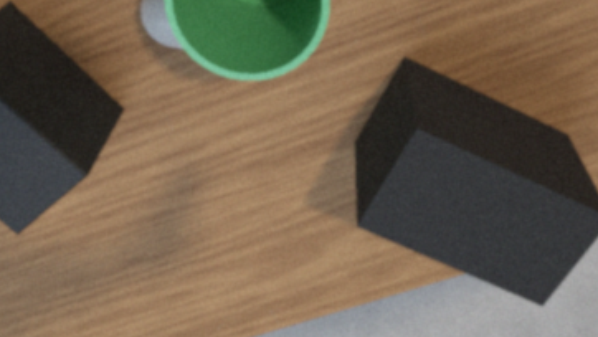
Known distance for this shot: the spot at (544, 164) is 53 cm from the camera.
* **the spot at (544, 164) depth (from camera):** 53 cm.
